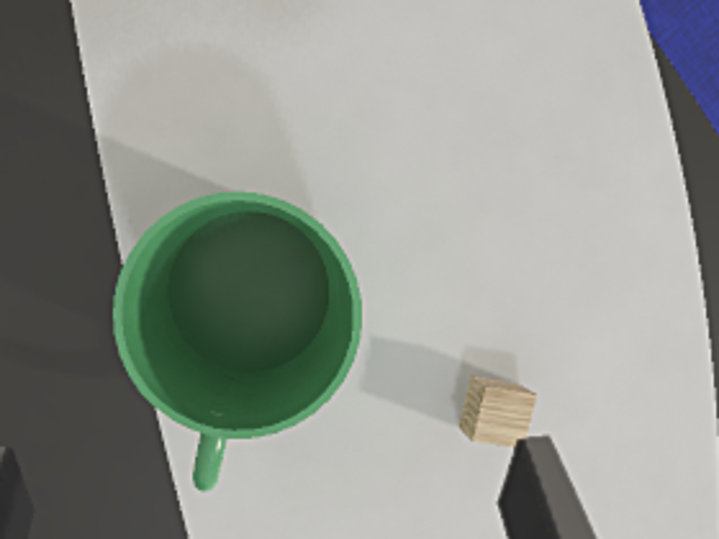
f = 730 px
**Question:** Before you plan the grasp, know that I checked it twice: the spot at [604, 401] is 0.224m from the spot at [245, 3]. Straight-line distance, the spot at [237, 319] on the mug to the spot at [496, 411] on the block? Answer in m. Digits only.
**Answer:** 0.106

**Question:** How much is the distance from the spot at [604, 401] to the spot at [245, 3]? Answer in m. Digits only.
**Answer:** 0.224

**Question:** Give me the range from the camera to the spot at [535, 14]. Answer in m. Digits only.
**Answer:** 0.29

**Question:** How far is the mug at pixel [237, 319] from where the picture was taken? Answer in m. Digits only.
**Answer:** 0.278

